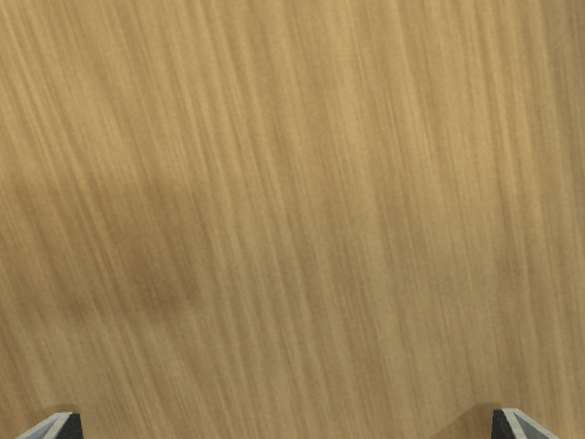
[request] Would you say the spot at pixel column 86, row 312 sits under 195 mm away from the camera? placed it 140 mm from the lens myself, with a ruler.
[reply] yes
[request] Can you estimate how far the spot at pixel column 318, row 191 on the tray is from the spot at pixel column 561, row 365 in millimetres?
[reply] 68
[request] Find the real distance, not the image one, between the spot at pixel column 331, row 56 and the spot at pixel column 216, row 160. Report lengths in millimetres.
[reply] 32
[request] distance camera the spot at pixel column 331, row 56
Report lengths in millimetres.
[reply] 118
